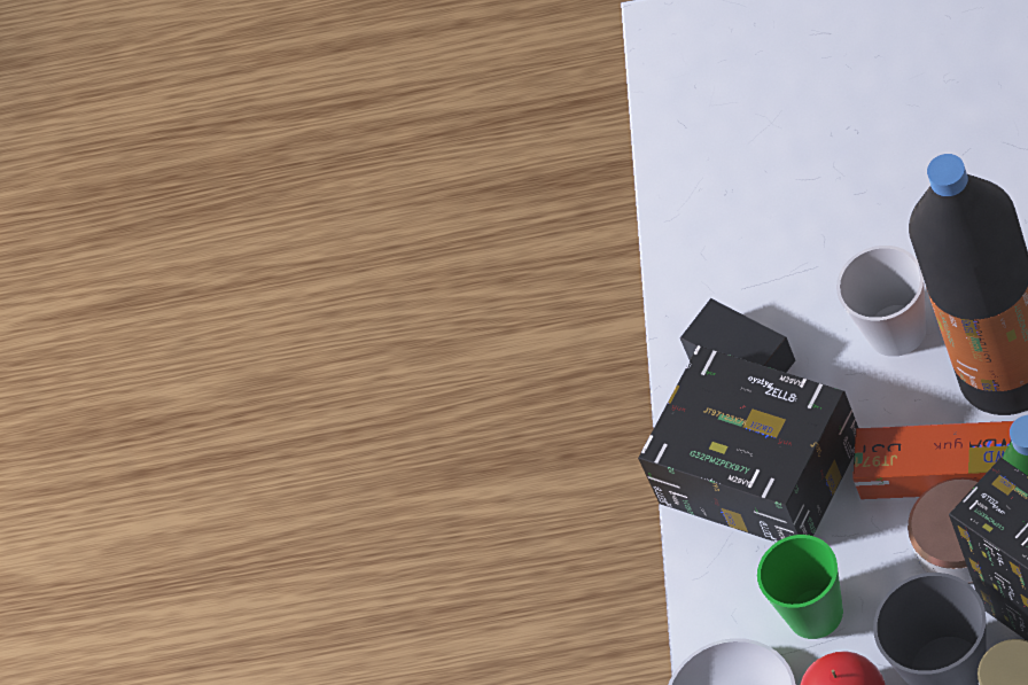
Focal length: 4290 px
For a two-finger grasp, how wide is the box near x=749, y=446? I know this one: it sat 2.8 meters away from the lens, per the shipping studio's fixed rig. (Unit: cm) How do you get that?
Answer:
Distance = 280.0 cm (as stated)
Opposite edges: (660, 417), (842, 477)
Span in pixels = √((842 - 660)² + (477 - 417)²) = 192 px
Physical span = distance · span in pixels / focal length = 280.0 · 192 / 4290 = 12.5 cm
